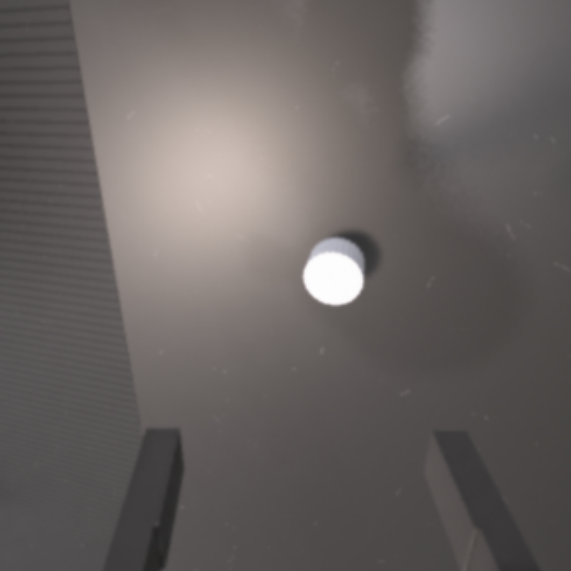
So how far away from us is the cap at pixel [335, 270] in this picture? 9.5 in.
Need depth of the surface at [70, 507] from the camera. 70.3 in.
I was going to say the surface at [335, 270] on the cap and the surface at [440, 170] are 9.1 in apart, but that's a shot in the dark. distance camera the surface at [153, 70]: 9 in.
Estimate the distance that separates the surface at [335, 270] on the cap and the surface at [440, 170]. 2.9 in.
